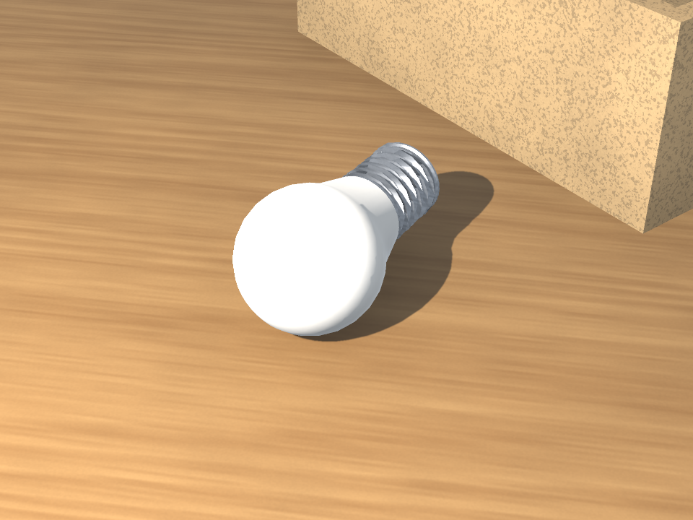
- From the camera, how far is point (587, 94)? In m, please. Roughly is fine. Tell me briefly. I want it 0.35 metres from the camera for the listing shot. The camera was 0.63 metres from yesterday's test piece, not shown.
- The z-distance from the camera to point (587, 94) is 0.38 metres.
